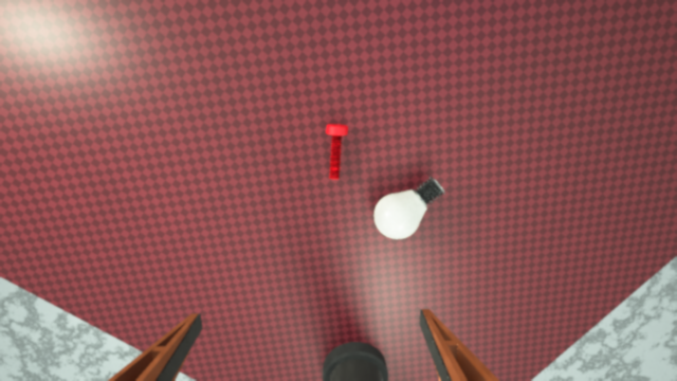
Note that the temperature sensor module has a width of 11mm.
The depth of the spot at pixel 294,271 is 399mm.
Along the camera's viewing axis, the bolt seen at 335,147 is 339mm out.
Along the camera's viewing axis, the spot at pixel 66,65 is 322mm out.
